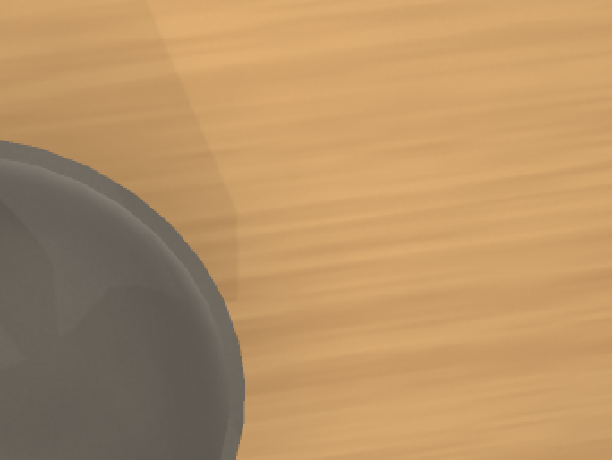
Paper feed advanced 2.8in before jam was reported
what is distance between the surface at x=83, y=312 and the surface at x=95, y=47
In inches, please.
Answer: Roughly 2.2in
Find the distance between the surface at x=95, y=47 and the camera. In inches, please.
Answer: Roughly 4.9in
